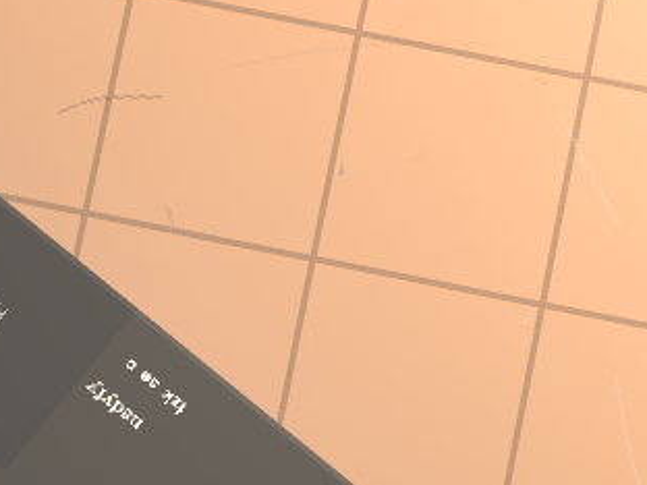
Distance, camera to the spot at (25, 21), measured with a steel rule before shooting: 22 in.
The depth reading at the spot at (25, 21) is 22 in.
